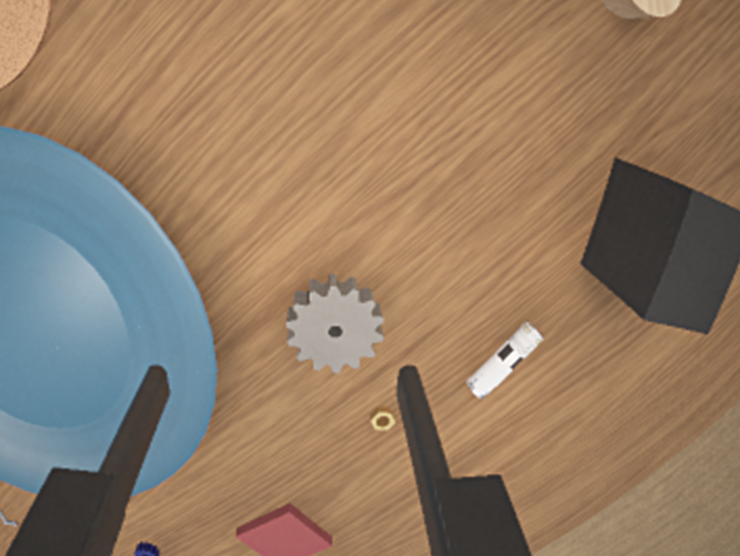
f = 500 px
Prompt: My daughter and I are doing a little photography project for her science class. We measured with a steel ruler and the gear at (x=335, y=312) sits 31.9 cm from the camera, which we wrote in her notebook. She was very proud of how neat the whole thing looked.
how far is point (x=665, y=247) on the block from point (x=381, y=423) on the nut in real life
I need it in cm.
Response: 24.3

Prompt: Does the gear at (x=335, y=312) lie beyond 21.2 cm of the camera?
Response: yes

